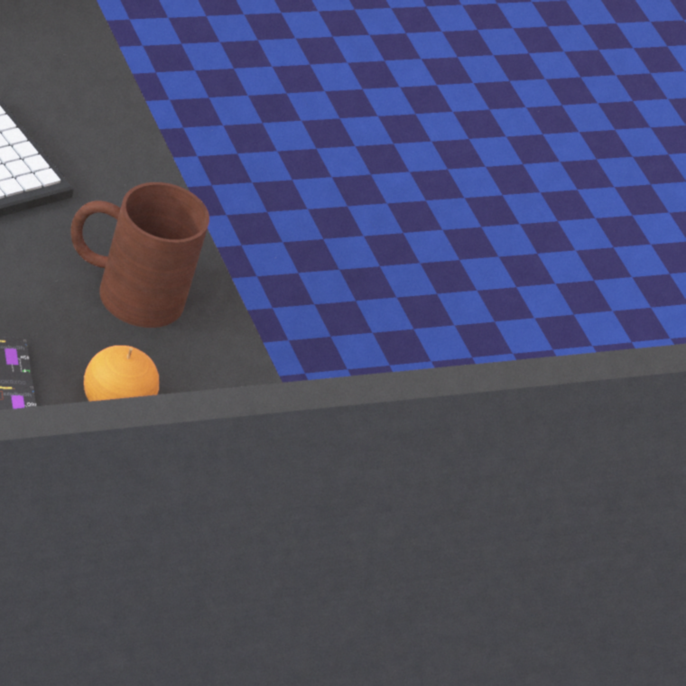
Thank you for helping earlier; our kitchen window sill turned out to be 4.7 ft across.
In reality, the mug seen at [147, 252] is 0.4 ft wide.
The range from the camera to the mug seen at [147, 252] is 7.1 ft.
